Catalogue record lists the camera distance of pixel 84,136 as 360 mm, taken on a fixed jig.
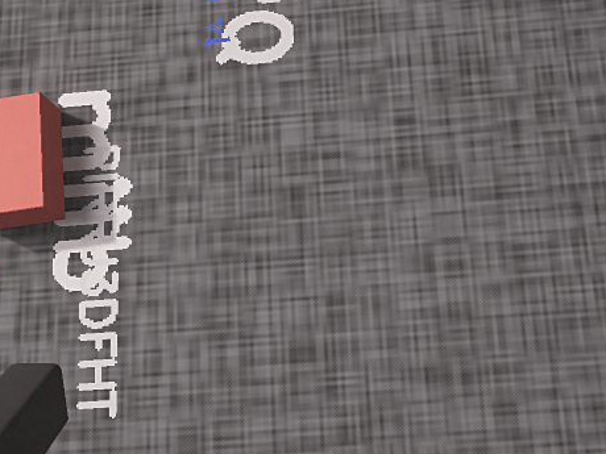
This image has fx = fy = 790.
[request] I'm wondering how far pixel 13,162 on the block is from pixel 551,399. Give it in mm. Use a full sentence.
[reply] Taking depth into account, pixel 13,162 on the block and pixel 551,399 are 238 mm apart.
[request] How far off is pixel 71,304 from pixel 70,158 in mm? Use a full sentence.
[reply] Measured point to point, pixel 70,158 and pixel 71,304 are 65 mm apart.
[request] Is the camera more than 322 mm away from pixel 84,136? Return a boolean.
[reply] true
